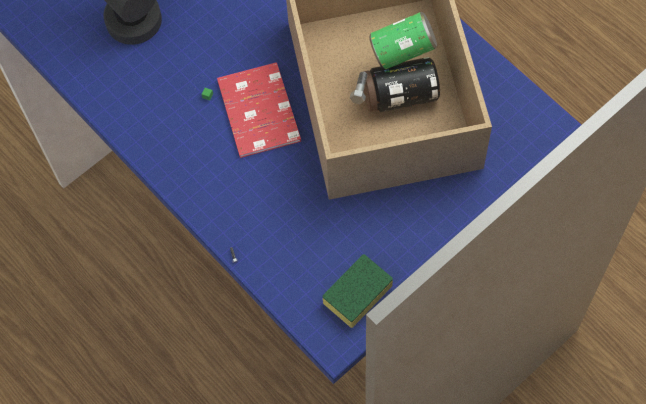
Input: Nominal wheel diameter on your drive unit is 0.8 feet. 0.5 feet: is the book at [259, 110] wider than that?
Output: no
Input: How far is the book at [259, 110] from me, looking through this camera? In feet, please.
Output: About 8.1 feet.
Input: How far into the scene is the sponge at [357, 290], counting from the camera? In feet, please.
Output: It's about 7.5 feet away.
